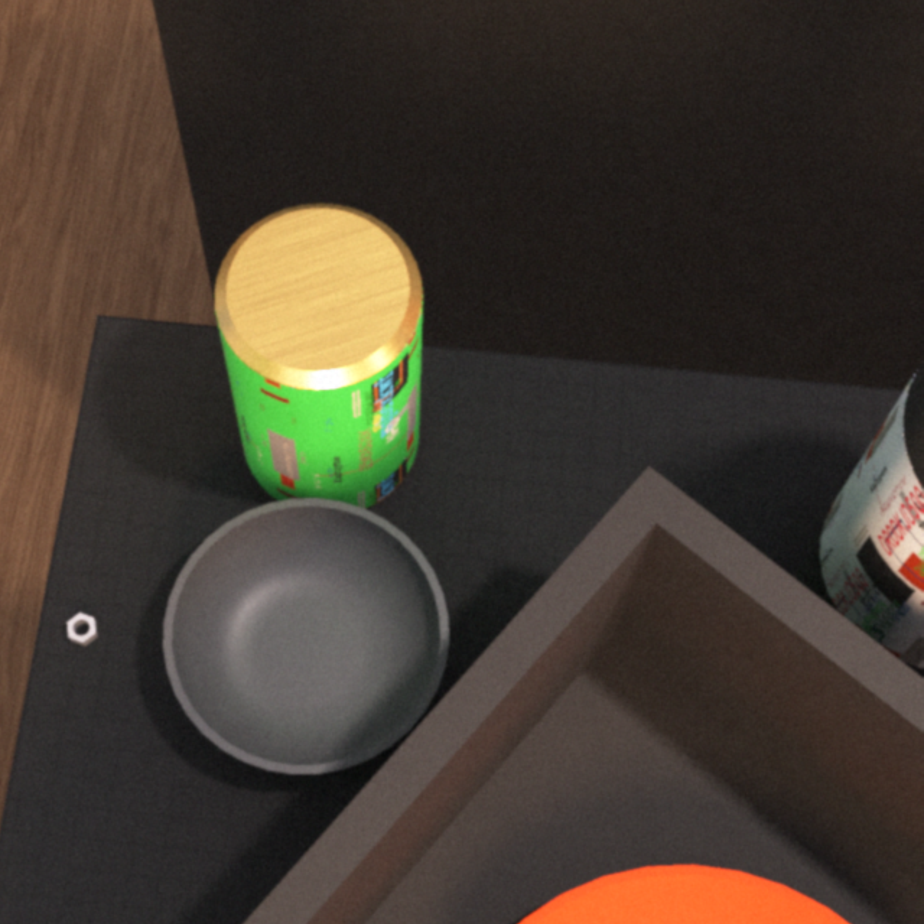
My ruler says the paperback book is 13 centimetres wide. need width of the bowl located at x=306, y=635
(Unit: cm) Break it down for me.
Distance: about 62.1 cm
Endpoints: (163, 635), (448, 635)
Span in pixels = 448 - 163 = 285 px
Focal length: about 1810 px
Physical span = distance * span in pixels / focal length = 62.1 * 285 / 1810 = 9.8 cm
